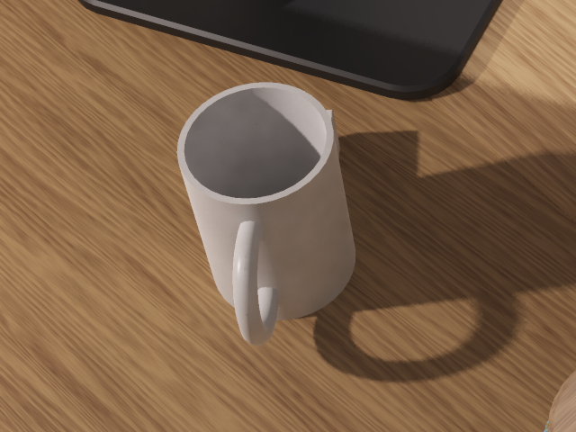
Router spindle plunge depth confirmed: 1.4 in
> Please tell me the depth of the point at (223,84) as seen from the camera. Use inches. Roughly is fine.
Approximately 32 in.
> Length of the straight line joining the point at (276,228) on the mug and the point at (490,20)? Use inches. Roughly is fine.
Approximately 8 in.
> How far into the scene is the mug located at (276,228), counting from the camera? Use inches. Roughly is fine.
Approximately 27 in.
